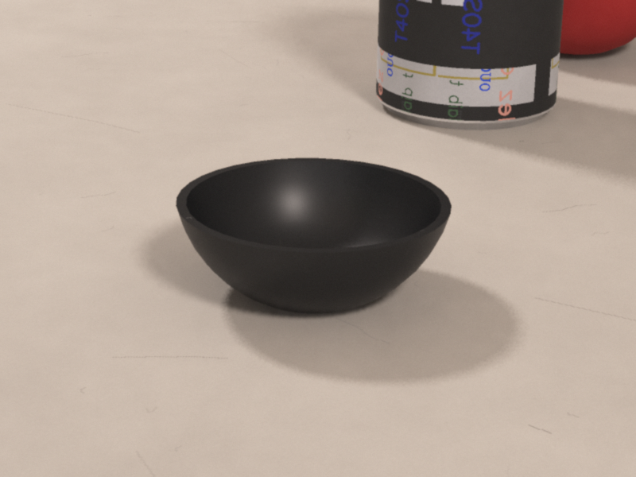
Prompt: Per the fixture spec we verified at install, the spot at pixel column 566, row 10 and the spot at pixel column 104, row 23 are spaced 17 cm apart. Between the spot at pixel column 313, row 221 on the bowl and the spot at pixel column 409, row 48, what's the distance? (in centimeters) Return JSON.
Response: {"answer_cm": 11}

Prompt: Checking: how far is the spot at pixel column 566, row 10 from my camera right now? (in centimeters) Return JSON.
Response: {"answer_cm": 53.9}

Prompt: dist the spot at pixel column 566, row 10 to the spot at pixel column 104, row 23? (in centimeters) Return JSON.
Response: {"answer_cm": 17}

